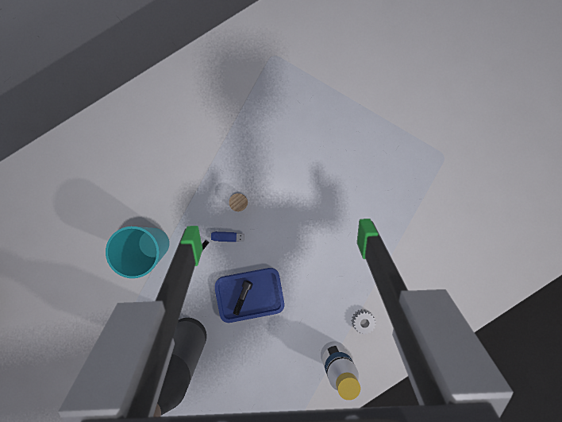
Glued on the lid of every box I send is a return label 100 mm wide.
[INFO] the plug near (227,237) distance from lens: 487 mm
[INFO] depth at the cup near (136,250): 474 mm
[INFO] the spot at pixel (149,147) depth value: 485 mm
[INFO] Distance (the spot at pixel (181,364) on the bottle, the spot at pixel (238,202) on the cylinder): 221 mm
